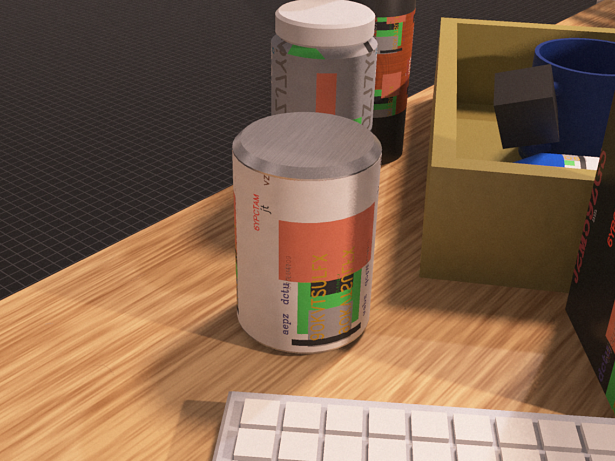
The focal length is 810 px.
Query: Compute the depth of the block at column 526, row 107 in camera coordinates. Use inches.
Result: 20.5 in
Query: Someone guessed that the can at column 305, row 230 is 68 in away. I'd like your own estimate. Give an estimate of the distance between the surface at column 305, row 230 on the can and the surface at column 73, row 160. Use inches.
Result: 67.2 in
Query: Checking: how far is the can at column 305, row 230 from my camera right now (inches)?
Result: 15.1 in
